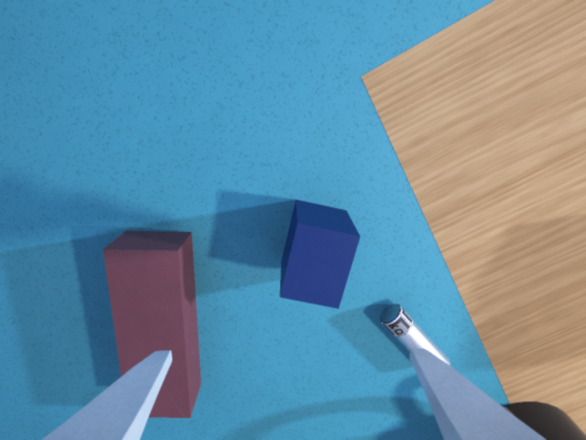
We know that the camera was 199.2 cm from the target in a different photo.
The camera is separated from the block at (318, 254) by 16.4 cm.
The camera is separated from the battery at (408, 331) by 20.8 cm.
